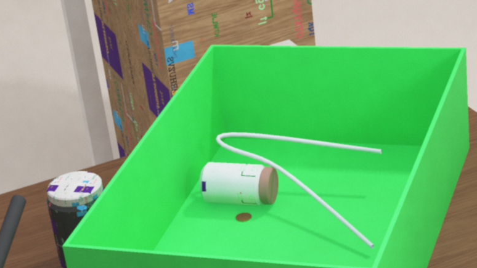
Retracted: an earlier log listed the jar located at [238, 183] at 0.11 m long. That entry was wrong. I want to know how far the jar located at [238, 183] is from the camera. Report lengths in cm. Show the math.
Real size ≈ 11.7 cm
Edge pixels: (200, 182), (278, 186)
Apparent size = √((278 - 200)² + (186 - 182)²) = 78 px
Focal length ≈ 1350 px
Depth = focal length · real size / apparent size = 1350 · 11.7 / 78 = 202.5 cm
